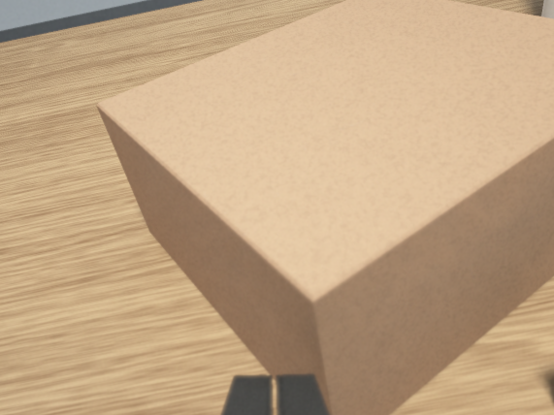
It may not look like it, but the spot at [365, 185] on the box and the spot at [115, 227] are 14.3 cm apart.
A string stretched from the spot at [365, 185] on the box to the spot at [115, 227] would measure 14.3 cm.
